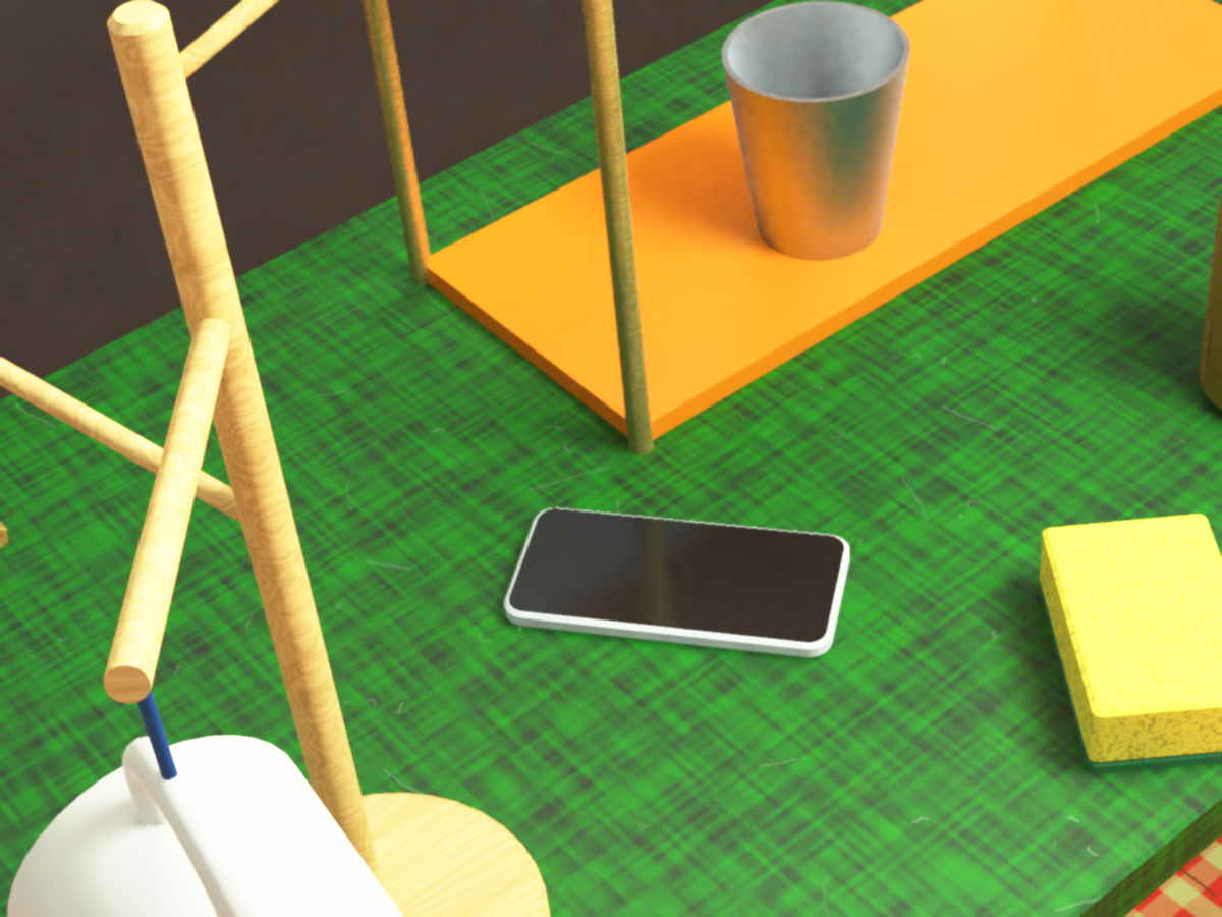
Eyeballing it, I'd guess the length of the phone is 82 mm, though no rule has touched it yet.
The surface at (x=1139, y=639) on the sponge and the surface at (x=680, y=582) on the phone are 196 mm apart.
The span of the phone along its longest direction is 141 mm.
